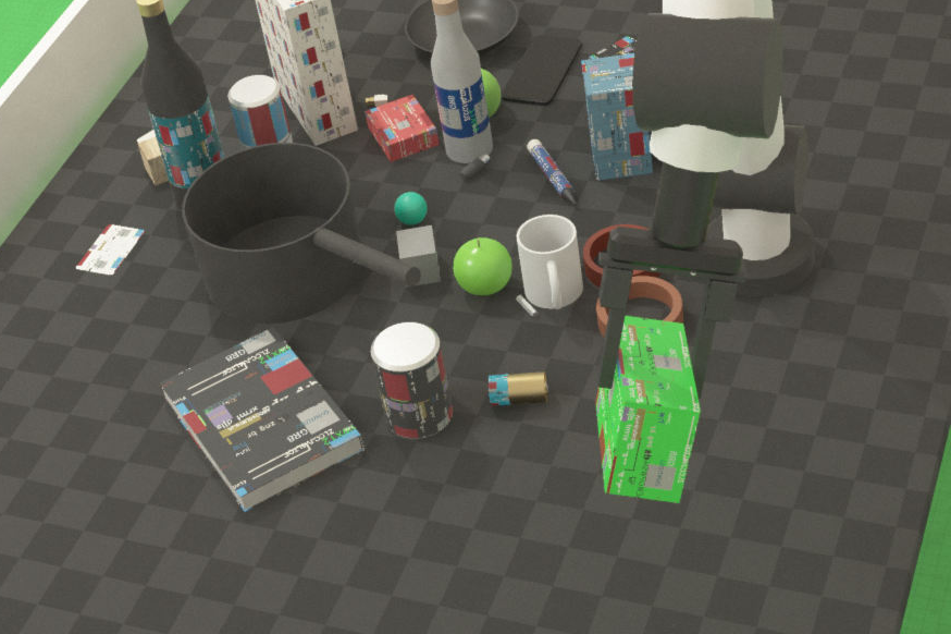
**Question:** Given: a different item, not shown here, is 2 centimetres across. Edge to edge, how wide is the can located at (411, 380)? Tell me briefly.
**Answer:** Measured across, the can located at (411, 380) comes to 7 centimetres.

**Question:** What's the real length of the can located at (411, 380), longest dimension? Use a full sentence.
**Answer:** The span of the can located at (411, 380) along its longest direction is 13 centimetres.

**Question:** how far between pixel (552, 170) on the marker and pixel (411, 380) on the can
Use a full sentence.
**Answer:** Taking depth into account, pixel (552, 170) on the marker and pixel (411, 380) on the can are 45 centimetres apart.

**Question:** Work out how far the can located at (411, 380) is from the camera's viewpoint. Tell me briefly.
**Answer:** The depth of the can located at (411, 380) is 209 centimetres.

